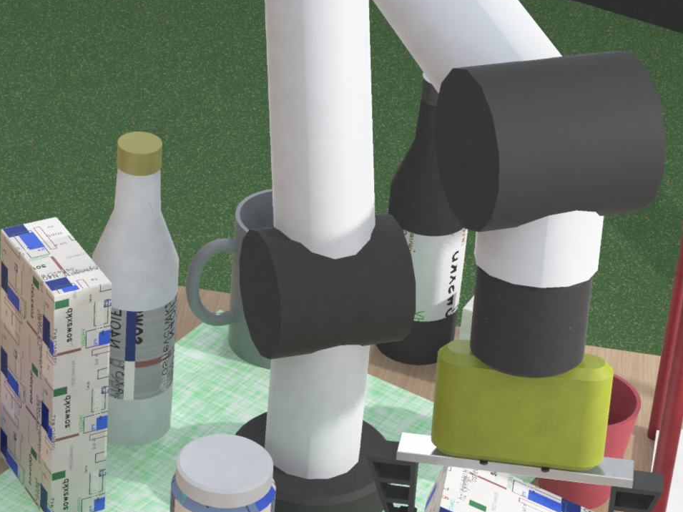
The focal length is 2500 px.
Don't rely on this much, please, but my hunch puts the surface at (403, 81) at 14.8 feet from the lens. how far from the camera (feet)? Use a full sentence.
Relative to the camera, the surface at (403, 81) sits at a depth of 13.6 feet.
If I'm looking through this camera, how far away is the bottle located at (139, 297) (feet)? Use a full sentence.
Seen from the camera, the bottle located at (139, 297) lies at a depth of 5.6 feet.
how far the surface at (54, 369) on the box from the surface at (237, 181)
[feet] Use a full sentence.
The 3D distance between the surface at (54, 369) on the box and the surface at (237, 181) comes to 7.3 feet.
